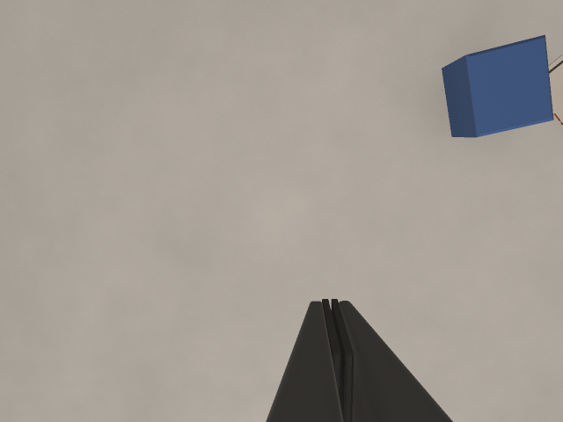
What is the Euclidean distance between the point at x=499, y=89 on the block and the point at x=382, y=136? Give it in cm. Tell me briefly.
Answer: approx 5.7 centimeters
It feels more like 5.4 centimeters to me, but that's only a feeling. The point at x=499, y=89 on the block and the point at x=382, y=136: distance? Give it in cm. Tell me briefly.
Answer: Straight line: 5.7 centimeters.
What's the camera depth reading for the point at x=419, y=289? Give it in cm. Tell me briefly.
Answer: 20.9 centimeters.
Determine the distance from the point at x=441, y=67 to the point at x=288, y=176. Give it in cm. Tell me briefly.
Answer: Approximately 9.5 centimeters.
